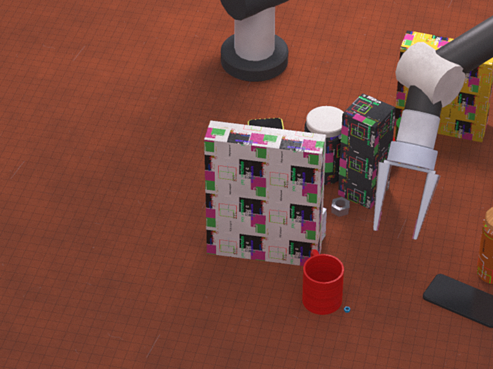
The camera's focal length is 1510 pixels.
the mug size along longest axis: 0.1 m.
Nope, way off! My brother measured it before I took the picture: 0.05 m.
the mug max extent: 0.05 m.
